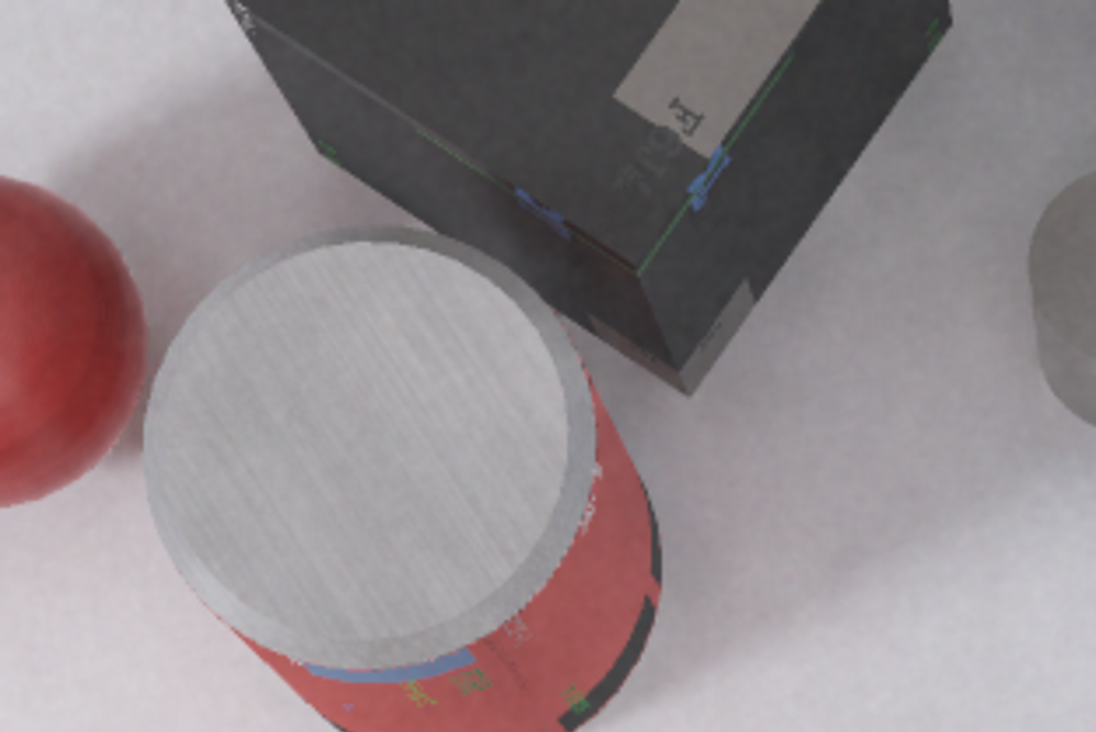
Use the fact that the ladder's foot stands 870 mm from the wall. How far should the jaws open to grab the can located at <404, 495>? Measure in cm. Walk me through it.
Depth: about 77.2 cm
Edges: (256, 650), (568, 338)
Size in the image = sqrt((568 - 256)^2 + (650 - 338)^2) = 441 px
Focal length: about 4770 px
True size = depth * size in the image / focal length = 77.2 * 441 / 4770 = 7.1 cm
